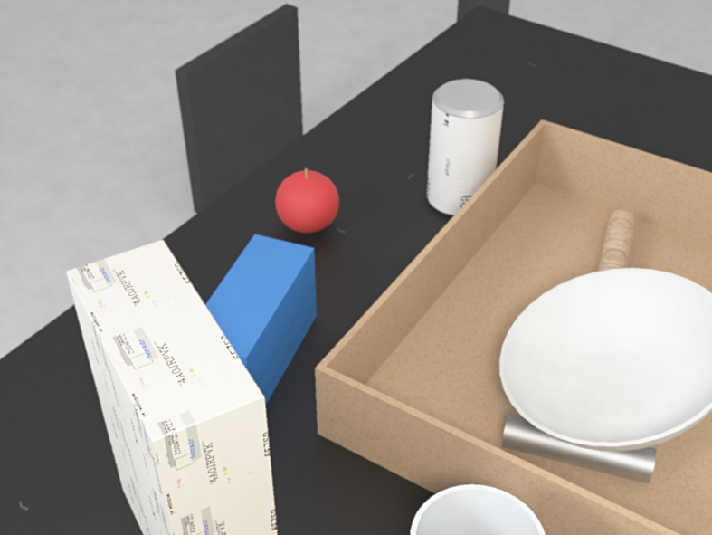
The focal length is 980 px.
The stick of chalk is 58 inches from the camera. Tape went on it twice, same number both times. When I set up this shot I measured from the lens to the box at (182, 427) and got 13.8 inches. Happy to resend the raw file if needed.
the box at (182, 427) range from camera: 13.8 inches
